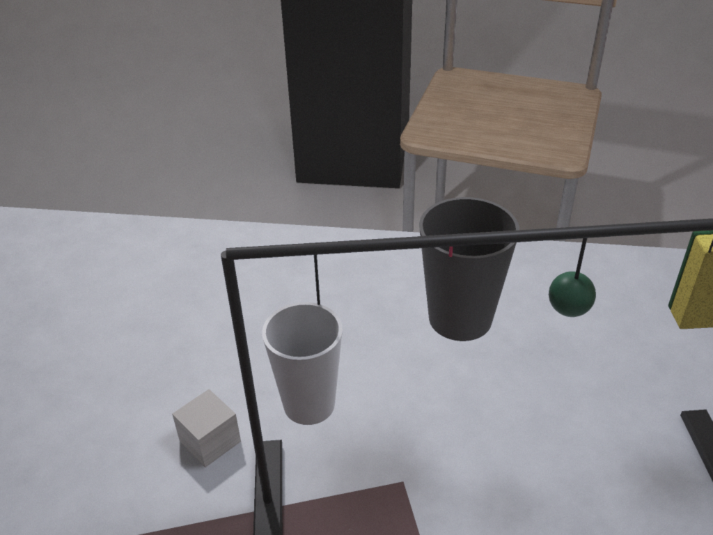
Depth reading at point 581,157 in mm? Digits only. 1772
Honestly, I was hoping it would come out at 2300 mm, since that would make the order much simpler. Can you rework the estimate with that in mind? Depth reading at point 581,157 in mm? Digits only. 1772
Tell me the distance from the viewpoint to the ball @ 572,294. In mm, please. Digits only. 657
